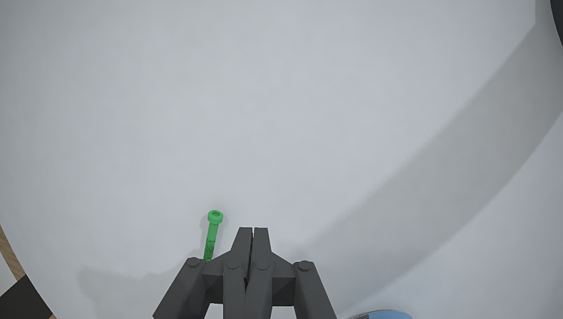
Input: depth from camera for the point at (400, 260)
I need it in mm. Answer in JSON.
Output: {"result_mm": 146}
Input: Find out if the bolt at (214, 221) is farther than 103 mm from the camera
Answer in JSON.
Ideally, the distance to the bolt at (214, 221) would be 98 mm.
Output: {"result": true}
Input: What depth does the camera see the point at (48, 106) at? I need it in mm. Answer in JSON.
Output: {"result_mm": 149}
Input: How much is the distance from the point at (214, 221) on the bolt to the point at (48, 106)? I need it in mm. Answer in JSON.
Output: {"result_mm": 177}
